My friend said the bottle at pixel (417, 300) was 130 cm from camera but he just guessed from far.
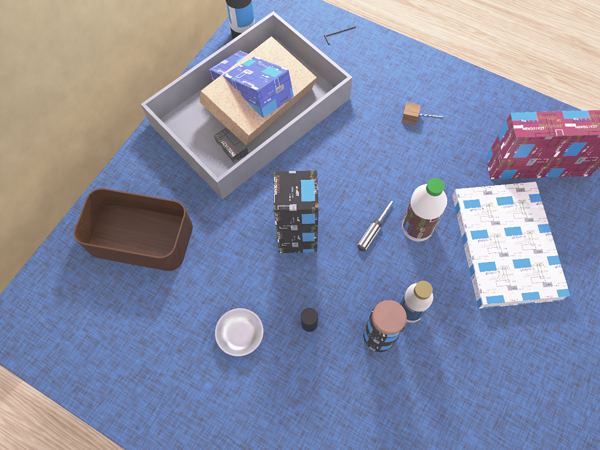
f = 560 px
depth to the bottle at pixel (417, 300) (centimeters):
97.3
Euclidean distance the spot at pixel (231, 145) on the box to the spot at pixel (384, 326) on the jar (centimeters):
52.9
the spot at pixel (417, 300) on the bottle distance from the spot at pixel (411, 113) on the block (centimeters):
45.7
